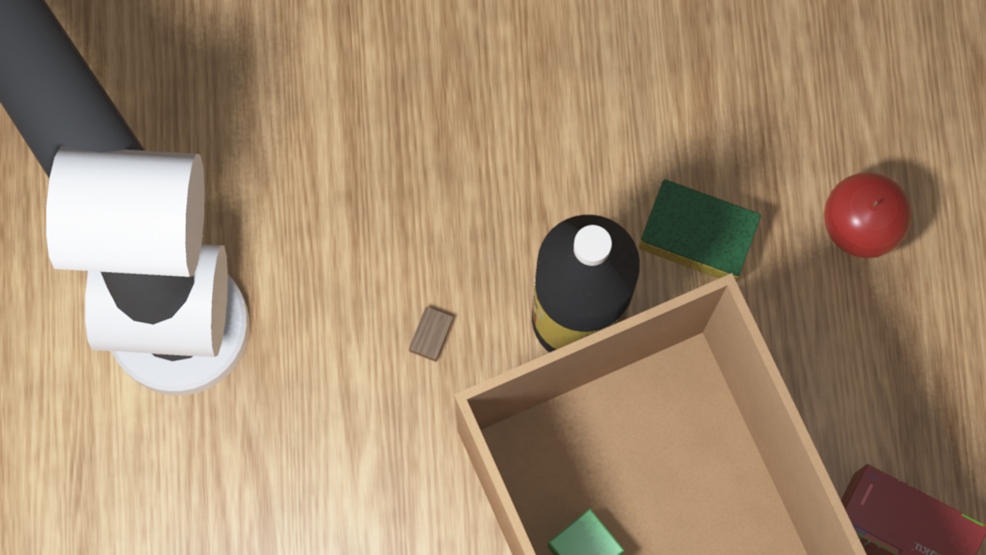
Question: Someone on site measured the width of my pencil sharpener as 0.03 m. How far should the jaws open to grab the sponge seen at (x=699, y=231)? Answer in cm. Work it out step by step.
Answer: Depth ≈ 203.5 cm
Edge pixels: (686, 266), (712, 196)
Size in the image = √((712 - 686)² + (266 - 196)²) = 75 px
Focal length ≈ 2140 px
Real size = depth × size in the image / focal length = 203.5 × 75 / 2140 = 7.1 cm
